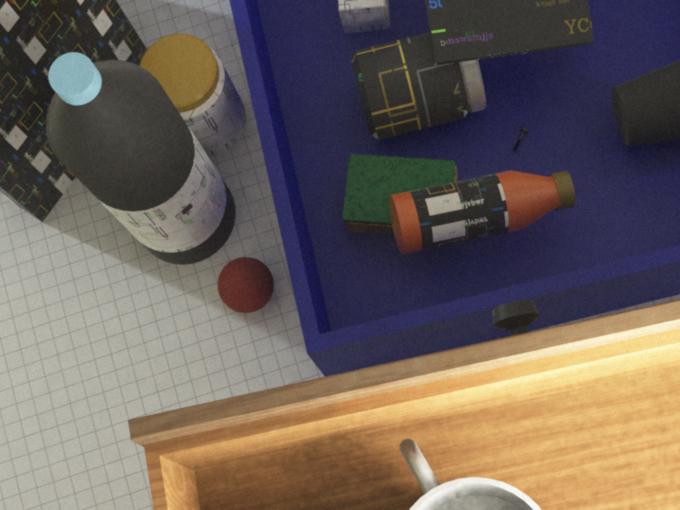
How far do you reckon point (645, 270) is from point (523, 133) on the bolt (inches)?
approx. 8 inches
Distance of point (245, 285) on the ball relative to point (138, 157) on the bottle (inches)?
approx. 7.9 inches
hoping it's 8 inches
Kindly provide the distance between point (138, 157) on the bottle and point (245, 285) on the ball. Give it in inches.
approx. 7.9 inches
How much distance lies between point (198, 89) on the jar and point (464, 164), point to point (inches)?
approx. 9.3 inches
